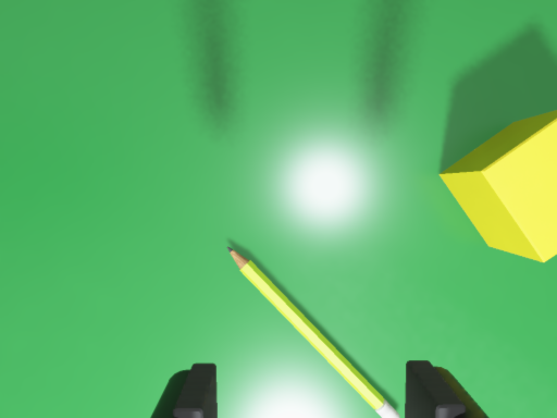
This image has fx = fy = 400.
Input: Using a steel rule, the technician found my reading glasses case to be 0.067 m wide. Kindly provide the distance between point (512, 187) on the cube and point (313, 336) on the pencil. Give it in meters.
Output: 0.116 m.
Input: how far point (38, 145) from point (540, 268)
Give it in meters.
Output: 0.271 m.
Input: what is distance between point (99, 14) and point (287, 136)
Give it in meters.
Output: 0.115 m.
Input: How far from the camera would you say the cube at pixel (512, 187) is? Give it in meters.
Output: 0.161 m.
